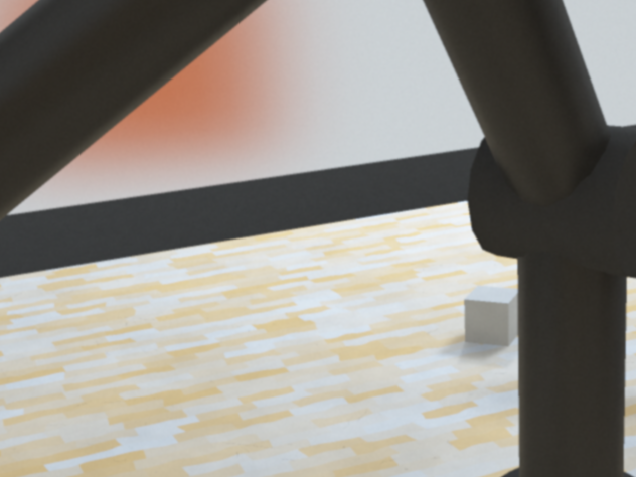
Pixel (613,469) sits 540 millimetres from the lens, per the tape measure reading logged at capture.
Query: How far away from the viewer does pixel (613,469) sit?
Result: 540 millimetres.
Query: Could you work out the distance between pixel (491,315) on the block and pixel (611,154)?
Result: 368 millimetres.
